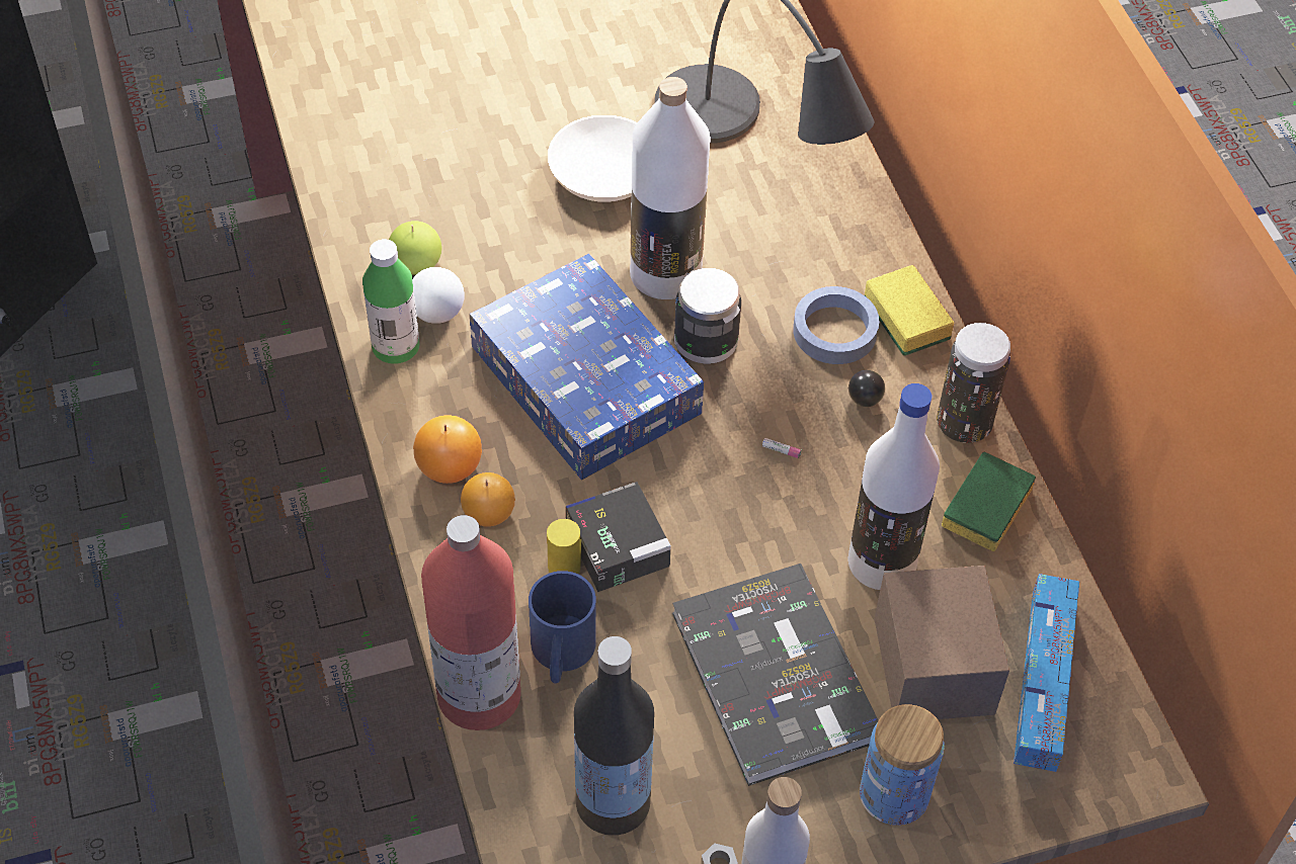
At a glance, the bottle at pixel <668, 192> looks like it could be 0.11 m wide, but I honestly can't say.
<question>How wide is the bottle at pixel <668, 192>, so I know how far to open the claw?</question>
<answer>approximately 0.09 m</answer>
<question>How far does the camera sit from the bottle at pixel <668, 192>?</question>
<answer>approximately 2.31 m</answer>
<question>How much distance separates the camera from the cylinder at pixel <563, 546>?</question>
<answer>approximately 2.17 m</answer>
